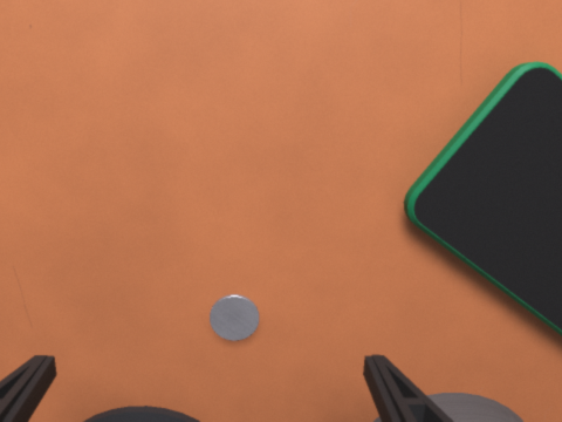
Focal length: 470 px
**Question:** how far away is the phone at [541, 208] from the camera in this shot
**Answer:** 19 cm

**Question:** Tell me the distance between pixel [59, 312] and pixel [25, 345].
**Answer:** 2.3 cm

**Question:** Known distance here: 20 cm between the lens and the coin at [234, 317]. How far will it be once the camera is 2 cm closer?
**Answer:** 18 cm

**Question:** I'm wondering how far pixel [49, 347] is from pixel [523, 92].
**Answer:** 21.7 cm

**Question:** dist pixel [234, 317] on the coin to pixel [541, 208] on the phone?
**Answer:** 13 cm

